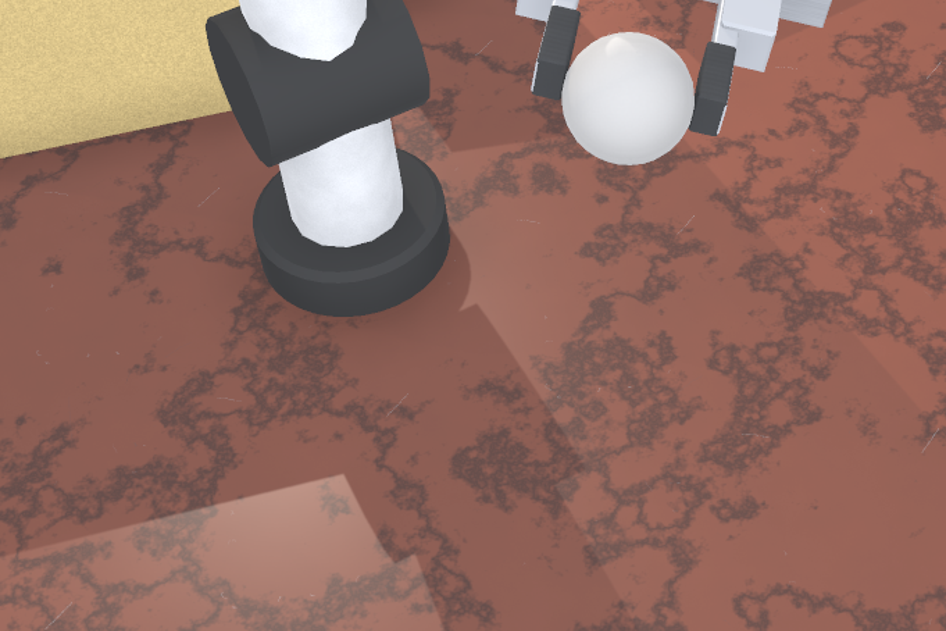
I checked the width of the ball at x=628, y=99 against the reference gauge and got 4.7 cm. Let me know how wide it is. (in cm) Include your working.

True size = 4.7 cm (your figure)
So the width is 4.7 cm.
